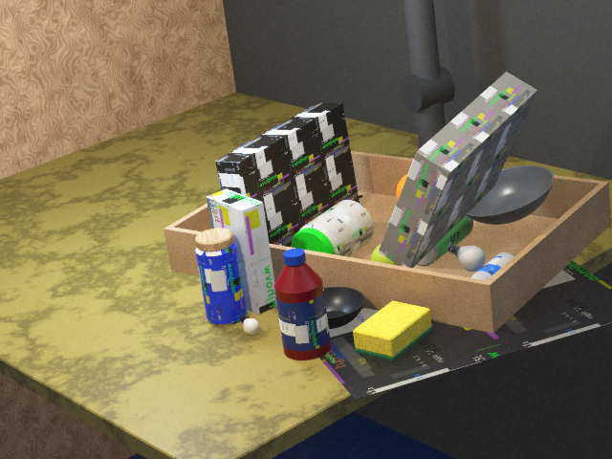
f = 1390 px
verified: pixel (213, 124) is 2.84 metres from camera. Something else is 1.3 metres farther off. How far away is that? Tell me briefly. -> Going by the figure you gave, it's 4.14 metres.
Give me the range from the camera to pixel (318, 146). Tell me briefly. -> 2.21 metres from the camera.
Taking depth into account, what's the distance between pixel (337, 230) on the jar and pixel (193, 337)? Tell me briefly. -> 0.28 metres
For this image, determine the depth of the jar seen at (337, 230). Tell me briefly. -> The camera is 2.08 metres from the jar seen at (337, 230).
